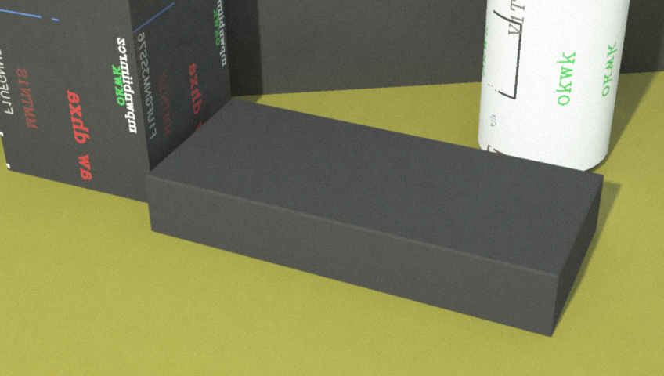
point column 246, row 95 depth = 48.8 cm
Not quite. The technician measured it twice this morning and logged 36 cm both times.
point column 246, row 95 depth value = 36 cm
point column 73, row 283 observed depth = 27.4 cm
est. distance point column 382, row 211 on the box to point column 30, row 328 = 9.1 cm
